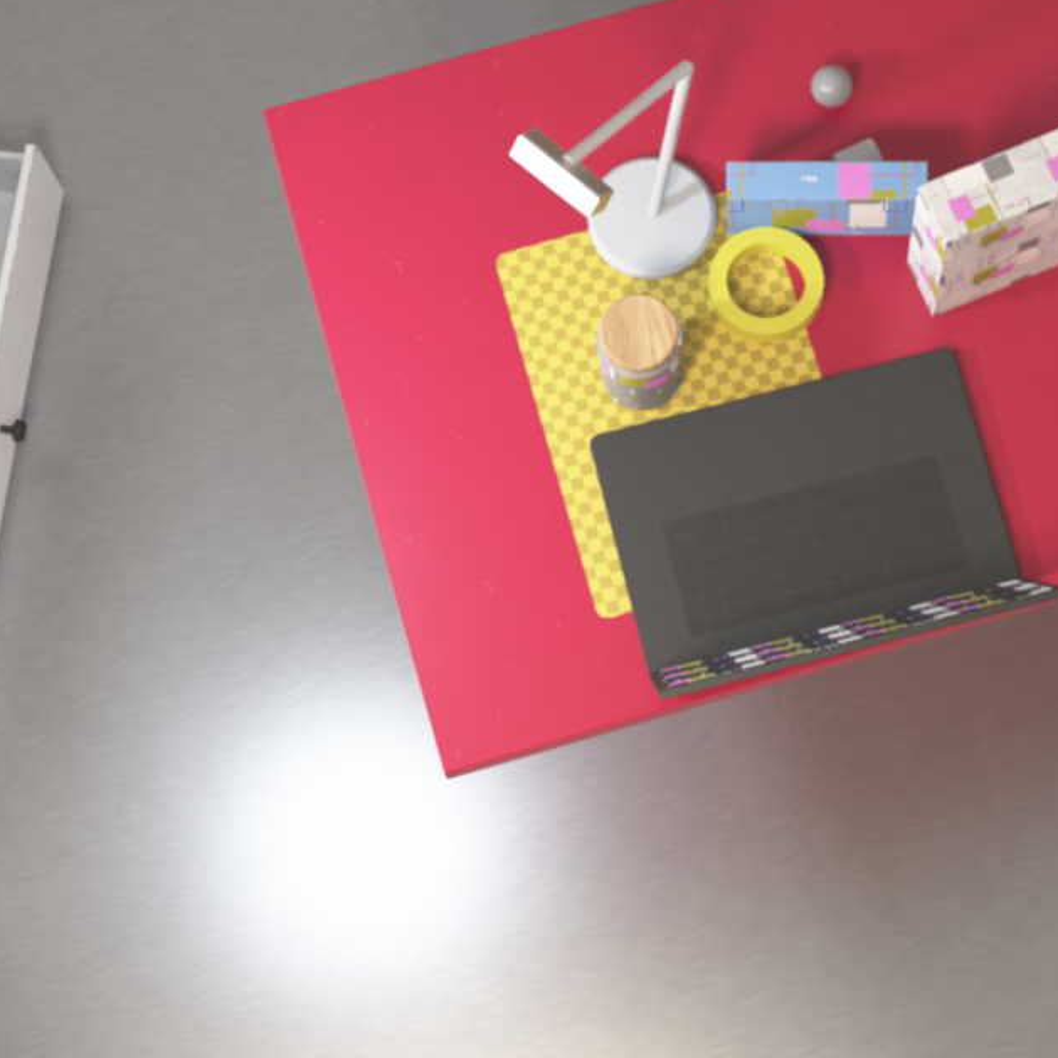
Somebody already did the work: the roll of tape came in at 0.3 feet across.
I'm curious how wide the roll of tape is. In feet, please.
0.3

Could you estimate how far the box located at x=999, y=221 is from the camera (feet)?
7.3

